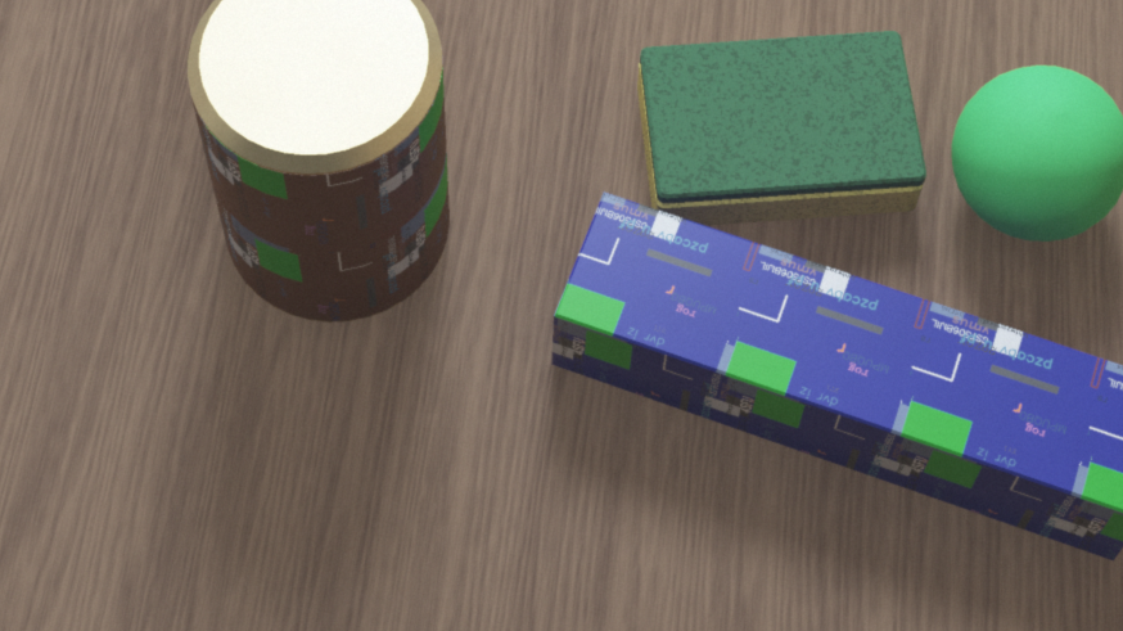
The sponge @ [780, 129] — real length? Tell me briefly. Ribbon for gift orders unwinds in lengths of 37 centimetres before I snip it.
About 8.9 centimetres, I think.
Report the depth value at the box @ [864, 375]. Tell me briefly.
Depth: 69.2 centimetres.
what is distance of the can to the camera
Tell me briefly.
65.1 centimetres or so.
